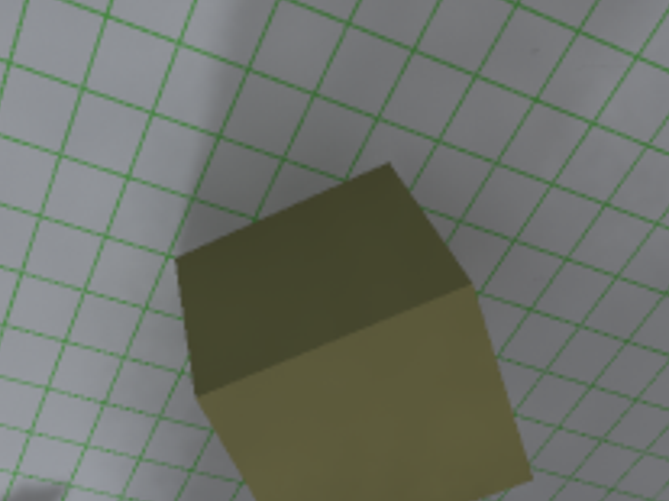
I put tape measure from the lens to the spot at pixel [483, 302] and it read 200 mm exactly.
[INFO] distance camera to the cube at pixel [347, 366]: 141 mm
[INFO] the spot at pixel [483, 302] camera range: 200 mm
